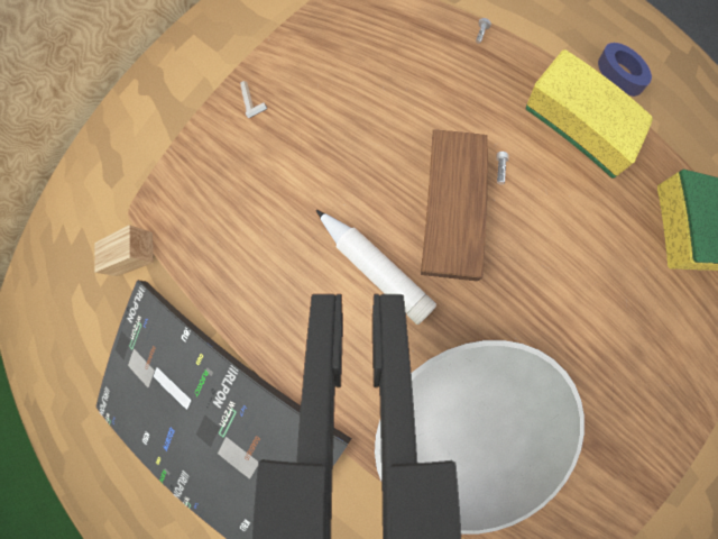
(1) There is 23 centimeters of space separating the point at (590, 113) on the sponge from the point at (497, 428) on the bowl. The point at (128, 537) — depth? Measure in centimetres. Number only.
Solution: 24
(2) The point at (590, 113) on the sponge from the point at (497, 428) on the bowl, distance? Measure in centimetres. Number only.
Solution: 23
